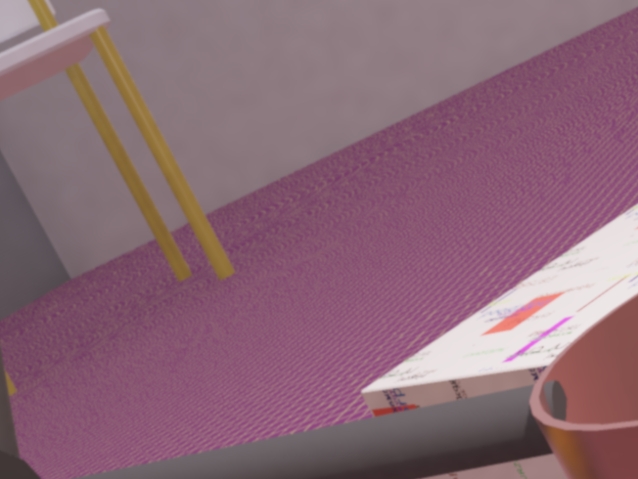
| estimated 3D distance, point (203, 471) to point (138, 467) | 2.8 cm |
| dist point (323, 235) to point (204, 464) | 176.4 cm |
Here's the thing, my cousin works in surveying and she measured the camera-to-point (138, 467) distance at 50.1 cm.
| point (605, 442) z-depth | 37.9 cm |
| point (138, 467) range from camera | 50.1 cm |
